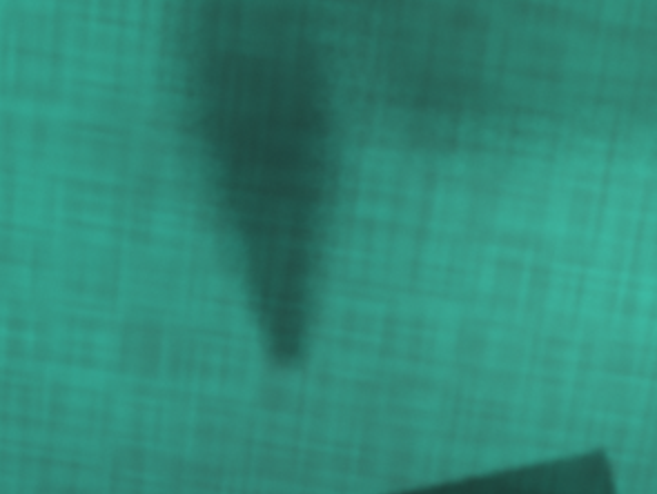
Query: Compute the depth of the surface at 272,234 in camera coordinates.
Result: 16.4 centimetres from the camera.
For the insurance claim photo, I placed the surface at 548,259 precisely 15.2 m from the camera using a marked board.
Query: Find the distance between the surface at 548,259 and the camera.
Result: That 15.2 m doesn't fit this picture. I'd estimate 15.2 centimetres.
